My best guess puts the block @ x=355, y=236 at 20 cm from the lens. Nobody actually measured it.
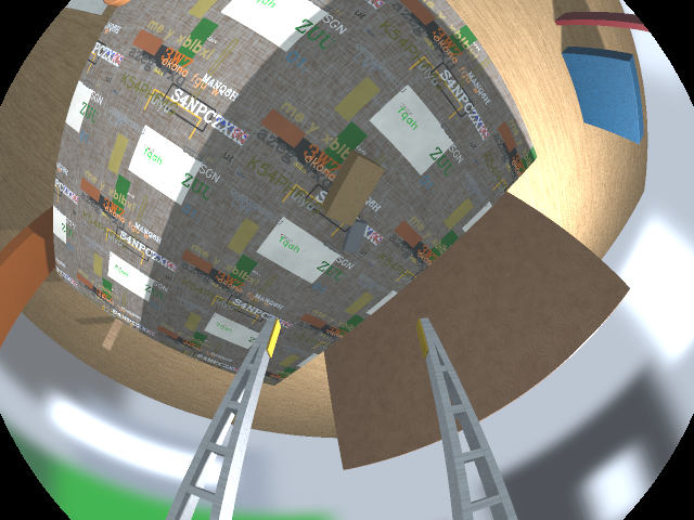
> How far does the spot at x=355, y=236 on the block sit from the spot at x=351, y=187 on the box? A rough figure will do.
10 cm.
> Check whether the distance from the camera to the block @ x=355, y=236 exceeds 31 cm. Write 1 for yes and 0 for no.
1
